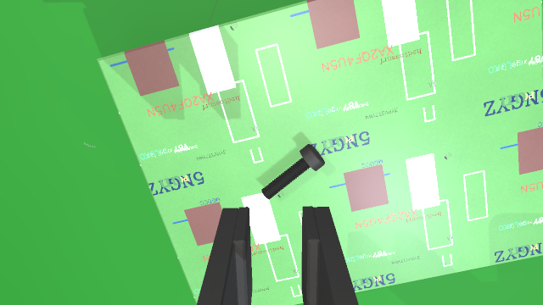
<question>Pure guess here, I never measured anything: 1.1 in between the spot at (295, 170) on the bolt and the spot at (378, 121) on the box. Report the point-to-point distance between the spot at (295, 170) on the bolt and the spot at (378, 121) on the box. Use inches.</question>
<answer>1.4 in.</answer>
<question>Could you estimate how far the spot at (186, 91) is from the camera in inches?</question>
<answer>5.1 in.</answer>
